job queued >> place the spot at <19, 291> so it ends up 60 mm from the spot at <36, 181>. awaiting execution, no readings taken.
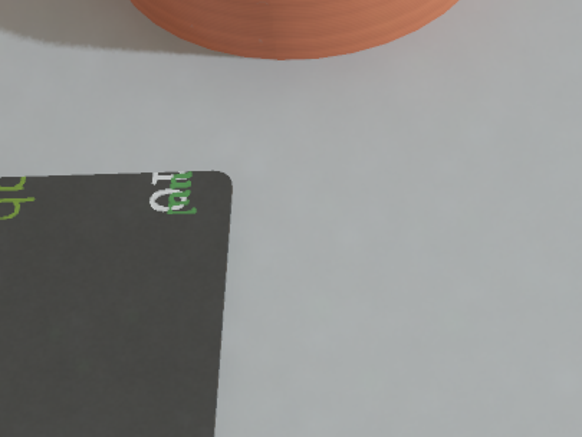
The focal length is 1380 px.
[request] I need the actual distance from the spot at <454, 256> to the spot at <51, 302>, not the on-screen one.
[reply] They're about 60 mm apart.
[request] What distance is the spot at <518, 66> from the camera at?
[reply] Roughly 231 mm.
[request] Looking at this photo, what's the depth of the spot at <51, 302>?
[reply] Approximately 205 mm.
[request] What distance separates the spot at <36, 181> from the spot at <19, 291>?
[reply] Straight line: 22 mm.
